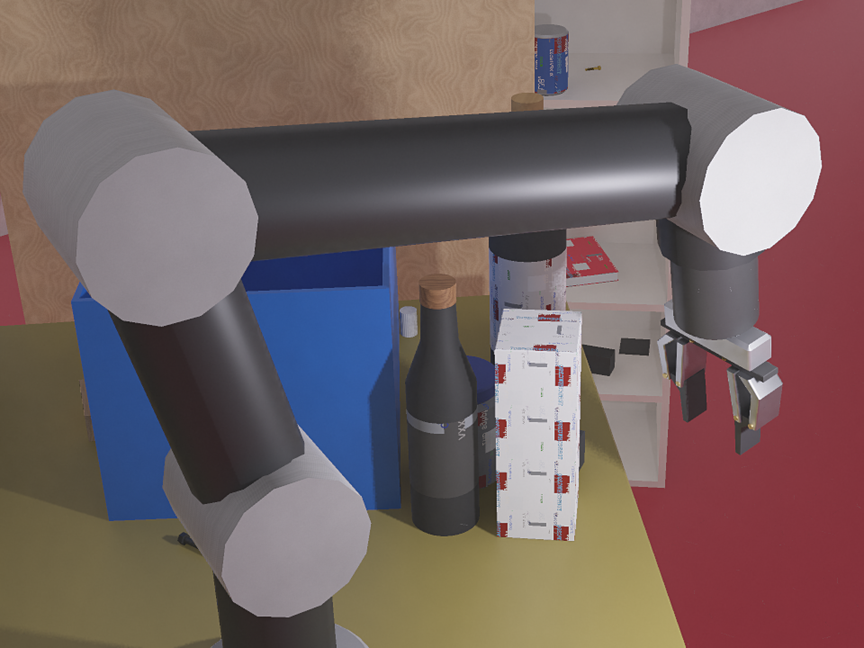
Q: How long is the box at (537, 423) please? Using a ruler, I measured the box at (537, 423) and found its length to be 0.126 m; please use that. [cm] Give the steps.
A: Actual span = 12.6 cm, as given
Answer: 12.6 cm
